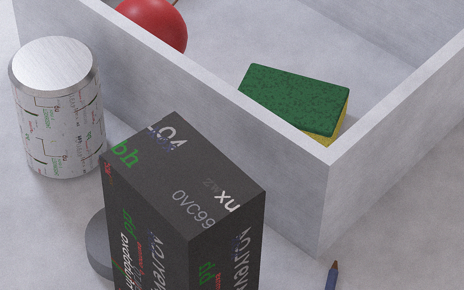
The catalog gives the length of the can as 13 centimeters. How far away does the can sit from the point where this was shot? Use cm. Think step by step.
Actual size ≈ 13.0 cm (your figure)
Edges: (49, 36), (65, 178)
Size in pixels = sqrt((65 - 49)^2 + (178 - 36)^2) = 143 px
Focal length ≈ 960 px
Distance = focal length * actual size / size in pixels = 960 * 13.0 / 143 = 87.3 cm
